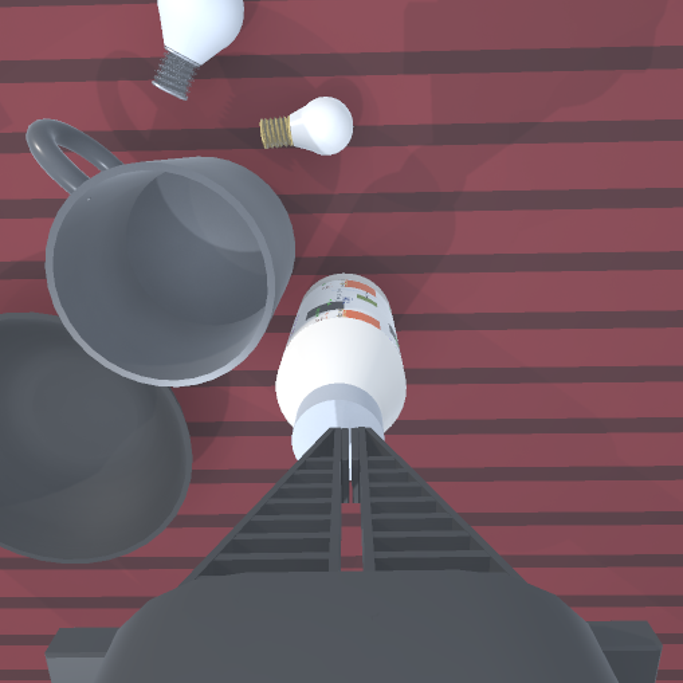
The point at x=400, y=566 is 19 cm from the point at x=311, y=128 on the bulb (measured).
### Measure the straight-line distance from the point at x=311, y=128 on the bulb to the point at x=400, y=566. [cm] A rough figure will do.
19 cm.

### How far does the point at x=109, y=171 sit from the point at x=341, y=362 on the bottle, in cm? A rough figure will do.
11 cm.

